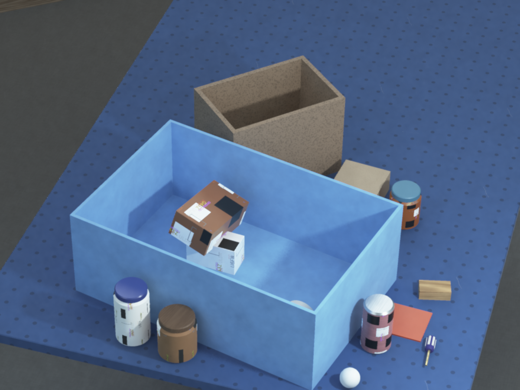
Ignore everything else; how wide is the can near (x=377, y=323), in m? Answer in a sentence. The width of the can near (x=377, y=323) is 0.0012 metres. I think there's been a mix-up: it looks like 0.06 metres, not 0.0012 metres.
